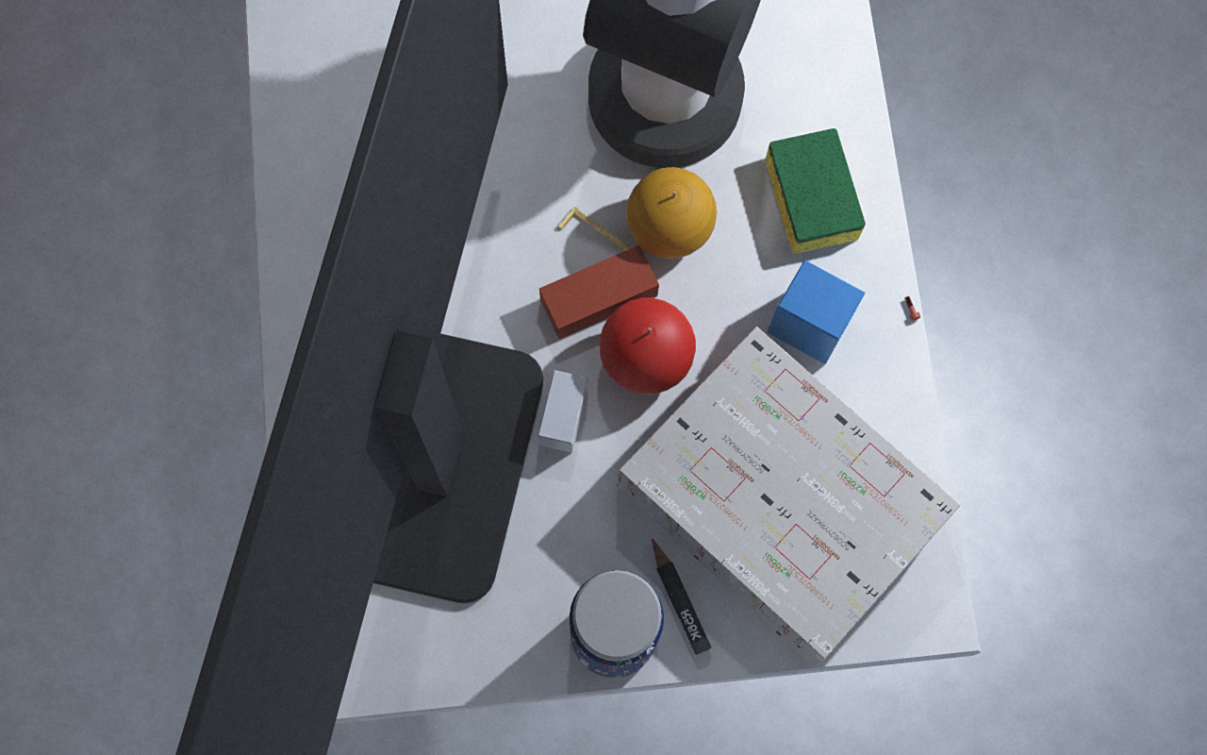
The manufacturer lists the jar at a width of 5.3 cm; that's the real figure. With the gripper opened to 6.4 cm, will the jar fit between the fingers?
yes

